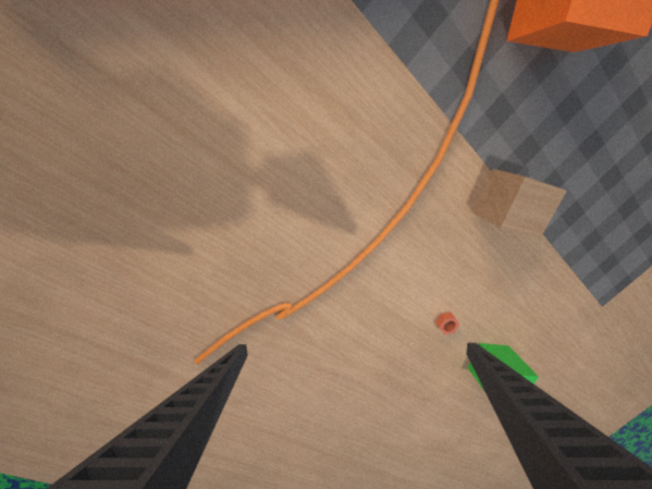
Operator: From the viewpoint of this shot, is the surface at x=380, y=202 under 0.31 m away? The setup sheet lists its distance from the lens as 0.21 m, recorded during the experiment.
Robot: yes
